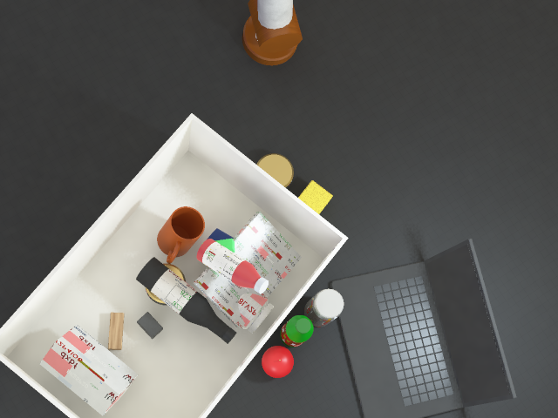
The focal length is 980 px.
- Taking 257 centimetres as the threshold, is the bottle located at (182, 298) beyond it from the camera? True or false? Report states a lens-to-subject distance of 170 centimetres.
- False.
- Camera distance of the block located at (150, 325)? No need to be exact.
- Approx. 174 centimetres.
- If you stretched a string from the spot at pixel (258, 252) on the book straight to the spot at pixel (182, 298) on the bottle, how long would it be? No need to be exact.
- Approx. 16 centimetres.
